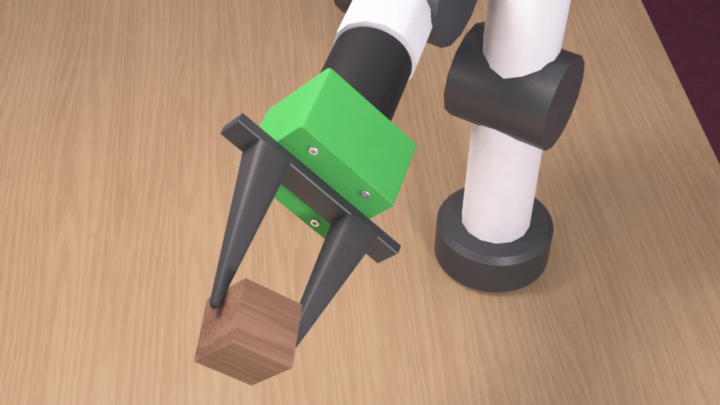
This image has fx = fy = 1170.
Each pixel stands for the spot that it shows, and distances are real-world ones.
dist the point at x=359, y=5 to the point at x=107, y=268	29.9 centimeters
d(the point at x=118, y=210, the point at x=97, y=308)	9.5 centimeters
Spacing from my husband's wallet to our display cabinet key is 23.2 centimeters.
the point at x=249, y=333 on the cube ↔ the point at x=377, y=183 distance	10.8 centimeters
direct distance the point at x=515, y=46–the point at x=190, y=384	29.4 centimeters
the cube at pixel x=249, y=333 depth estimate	49.6 centimeters
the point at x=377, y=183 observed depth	56.2 centimeters
